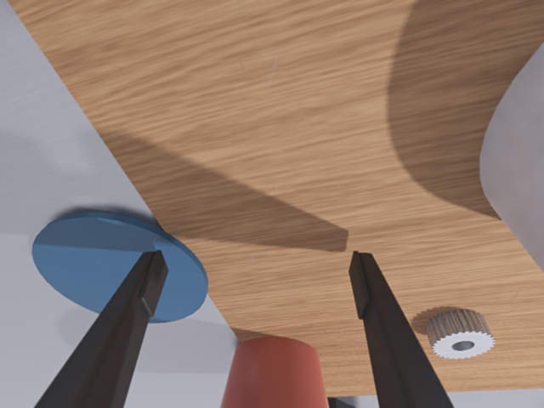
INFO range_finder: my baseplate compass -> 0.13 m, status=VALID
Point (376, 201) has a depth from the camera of 0.13 m.
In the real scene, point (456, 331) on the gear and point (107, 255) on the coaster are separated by 0.2 m, point to point.
